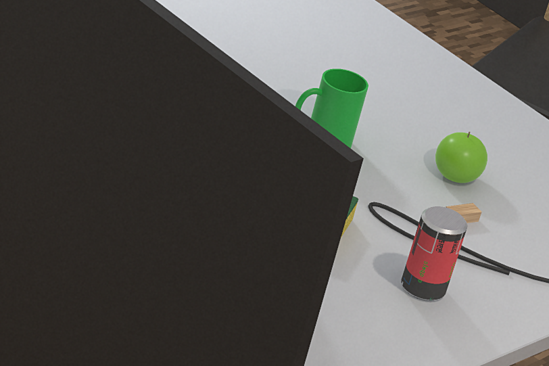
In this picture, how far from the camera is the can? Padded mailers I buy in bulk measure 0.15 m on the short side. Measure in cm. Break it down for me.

Real size ≈ 13.4 cm
Opposite edges: (419, 298), (448, 208)
Apparent size = √((448 − 419)² + (298 − 208)²) = 95 px
Focal length ≈ 1880 px
Depth = focal length × real size / apparent size = 1880 × 13.4 / 95 = 265.2 cm
